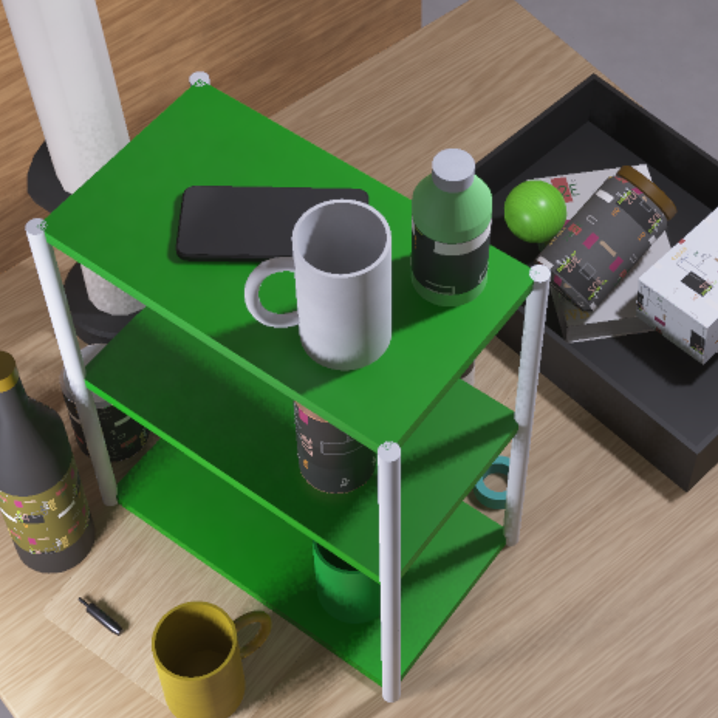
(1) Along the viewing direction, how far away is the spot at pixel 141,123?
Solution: Depth: 207 centimetres.
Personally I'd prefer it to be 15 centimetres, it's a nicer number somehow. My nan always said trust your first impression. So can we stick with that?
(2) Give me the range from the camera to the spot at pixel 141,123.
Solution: That's 207 centimetres.
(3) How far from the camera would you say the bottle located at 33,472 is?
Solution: 149 centimetres or so.
